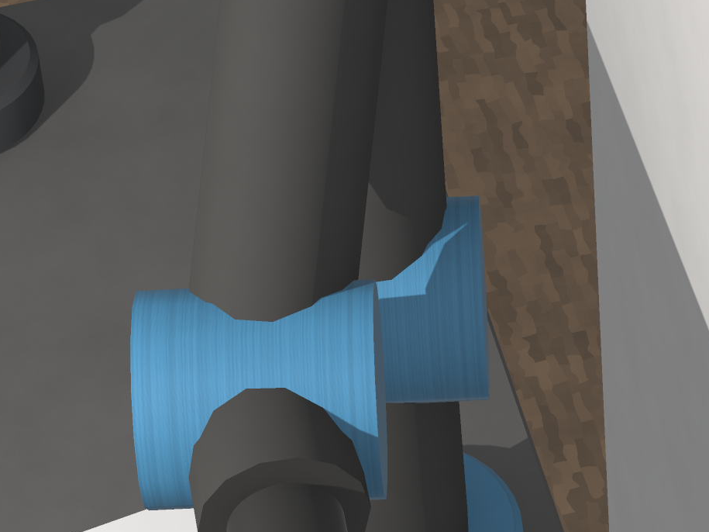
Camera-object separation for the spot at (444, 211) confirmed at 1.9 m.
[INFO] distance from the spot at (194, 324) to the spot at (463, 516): 0.3 m
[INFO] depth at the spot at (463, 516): 2 m
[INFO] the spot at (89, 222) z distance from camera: 2.2 m
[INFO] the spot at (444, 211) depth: 1.9 m
